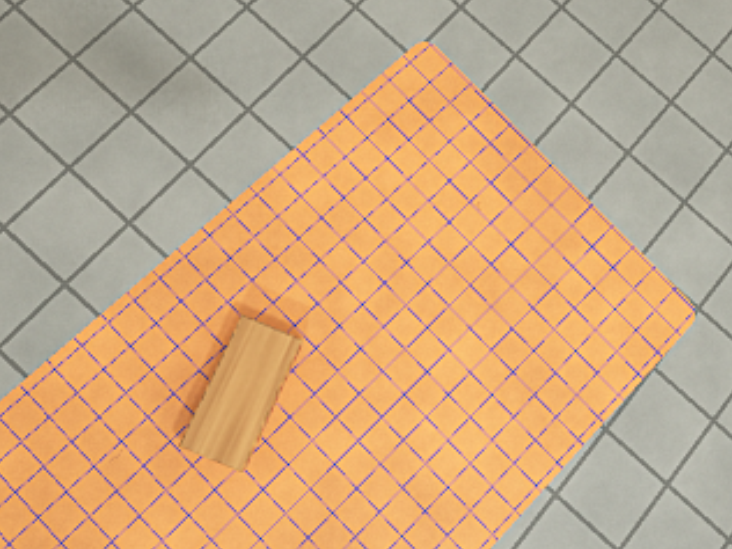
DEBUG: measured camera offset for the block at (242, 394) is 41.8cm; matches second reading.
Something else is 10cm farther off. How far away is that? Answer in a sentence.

Going by the figure you gave, it's 51.8cm.

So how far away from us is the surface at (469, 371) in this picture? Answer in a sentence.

The z-distance from the camera to the surface at (469, 371) is 44.1cm.

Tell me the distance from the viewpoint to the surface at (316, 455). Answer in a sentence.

The camera sees the surface at (316, 455) at a depth of 43.3cm.

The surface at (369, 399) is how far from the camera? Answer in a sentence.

The camera depth at the surface at (369, 399) is 43.8cm.

